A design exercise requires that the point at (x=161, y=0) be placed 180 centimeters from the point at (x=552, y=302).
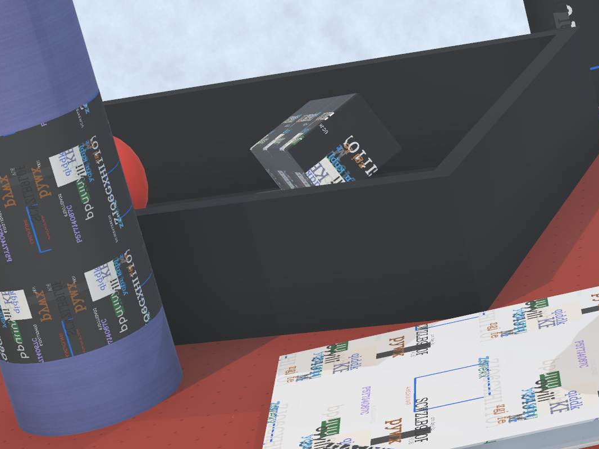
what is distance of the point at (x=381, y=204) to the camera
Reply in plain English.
The point at (x=381, y=204) sits about 101.6 centimeters away.

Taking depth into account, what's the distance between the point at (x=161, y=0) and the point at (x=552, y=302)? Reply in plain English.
approx 308.5 centimeters

